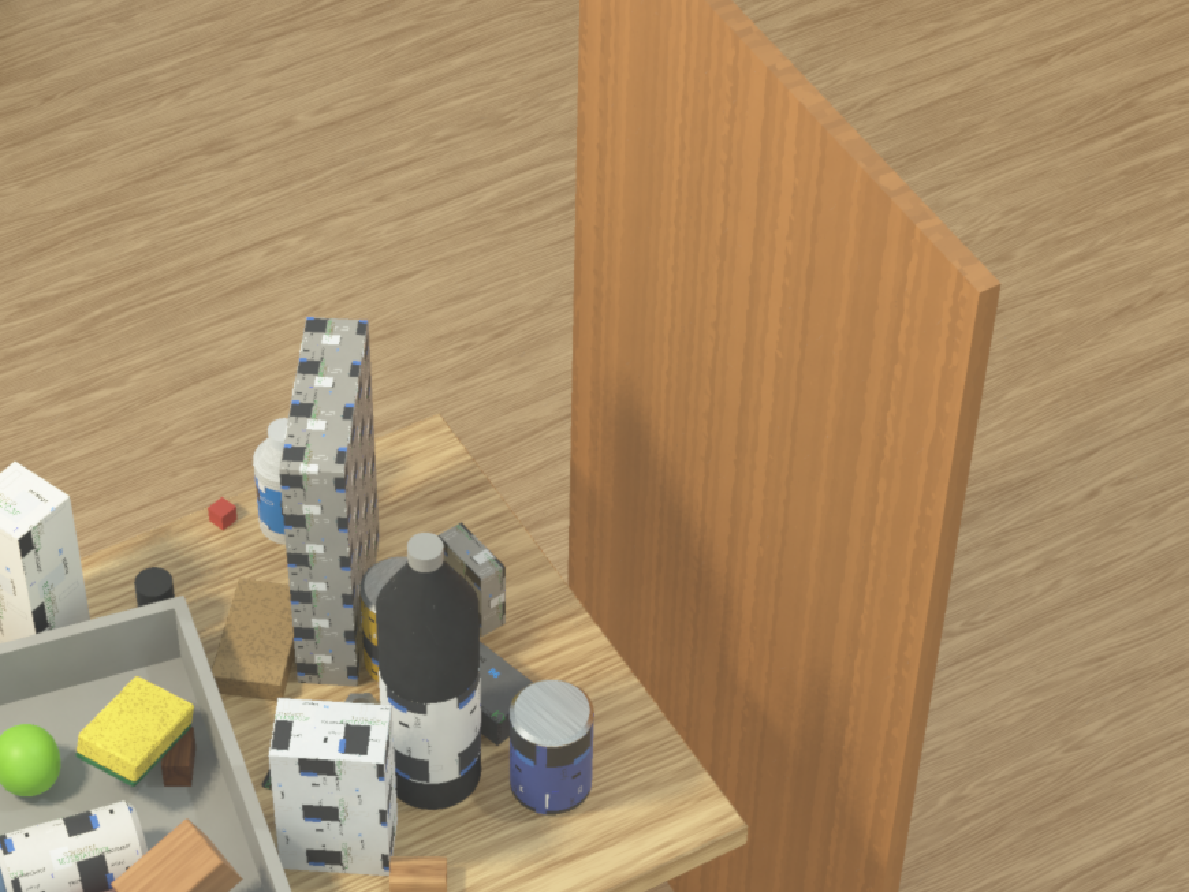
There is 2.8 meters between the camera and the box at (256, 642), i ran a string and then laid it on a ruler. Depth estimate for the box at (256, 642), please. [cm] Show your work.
Distance from the camera = 280.0 cm (your figure)
So the depth is 280.0 cm.
